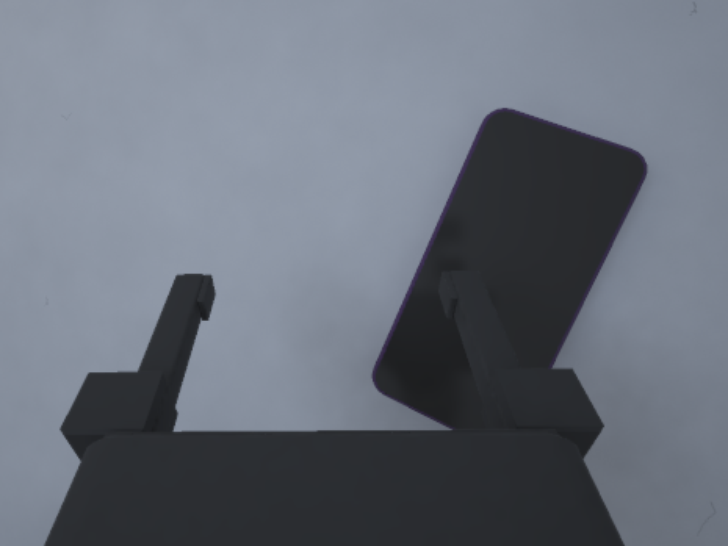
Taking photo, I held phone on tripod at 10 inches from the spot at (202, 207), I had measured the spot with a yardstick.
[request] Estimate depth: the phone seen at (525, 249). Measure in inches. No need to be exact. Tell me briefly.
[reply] That's 9 inches.
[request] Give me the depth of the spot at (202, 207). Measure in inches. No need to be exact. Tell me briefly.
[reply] It's 10 inches, as stated.
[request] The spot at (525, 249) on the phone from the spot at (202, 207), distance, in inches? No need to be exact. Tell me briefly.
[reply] I get 7 inches.
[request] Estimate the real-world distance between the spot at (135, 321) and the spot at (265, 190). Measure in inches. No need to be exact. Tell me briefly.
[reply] Straight line: 5 inches.
